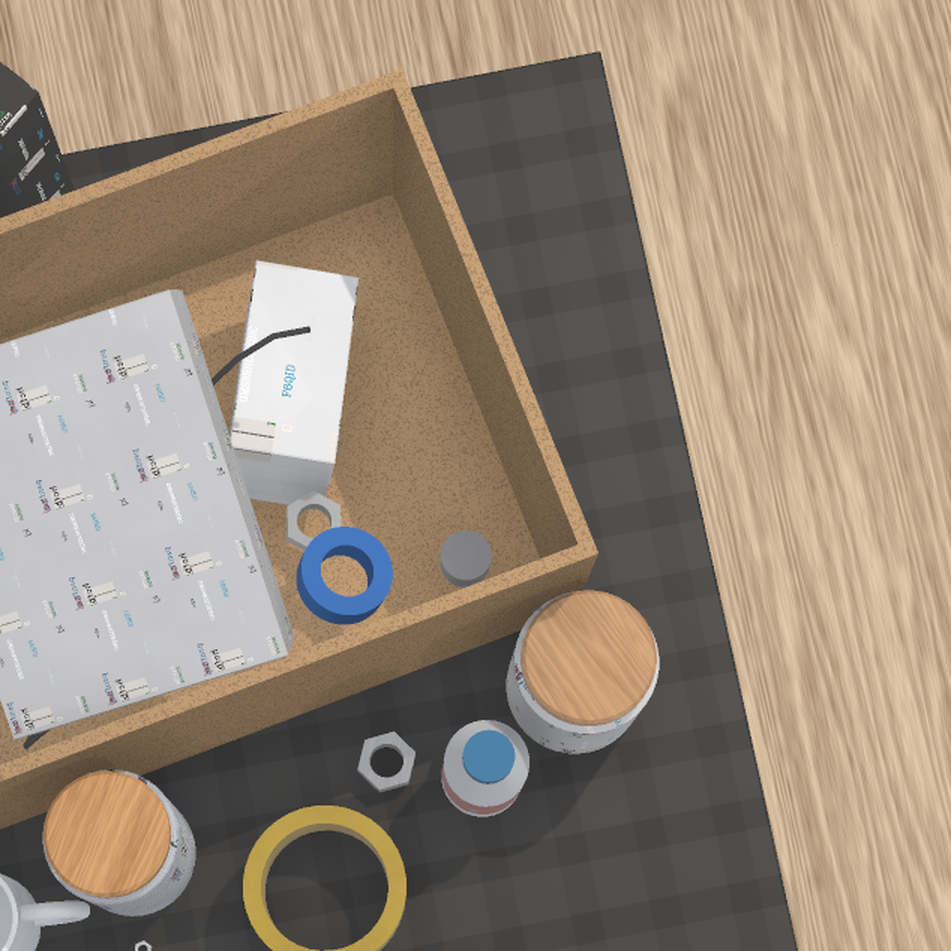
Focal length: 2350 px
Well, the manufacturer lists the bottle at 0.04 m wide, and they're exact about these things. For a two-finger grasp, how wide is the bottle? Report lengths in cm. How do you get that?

Real size ≈ 4.0 cm (your figure)
Answer: 4.0 cm
